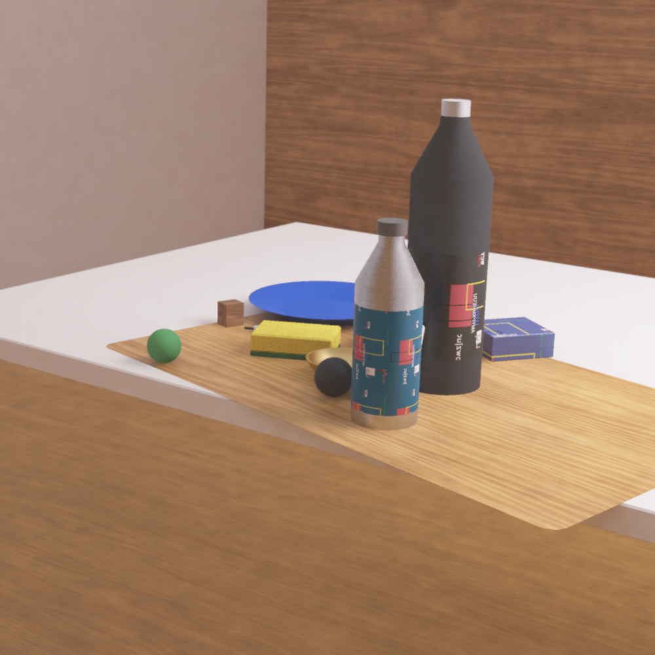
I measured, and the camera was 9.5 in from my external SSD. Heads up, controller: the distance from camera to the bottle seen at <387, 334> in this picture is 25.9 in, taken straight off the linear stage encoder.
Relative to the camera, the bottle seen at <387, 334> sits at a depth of 25.9 in.
